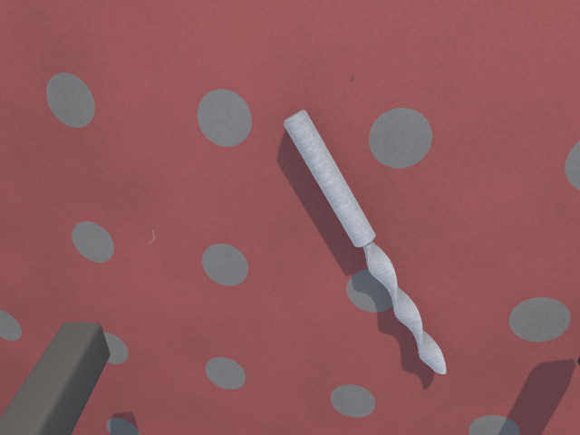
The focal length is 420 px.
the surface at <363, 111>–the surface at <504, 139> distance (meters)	0.03
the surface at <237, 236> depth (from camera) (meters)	0.112
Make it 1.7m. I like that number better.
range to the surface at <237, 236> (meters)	0.112
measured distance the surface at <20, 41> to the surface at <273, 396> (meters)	0.12
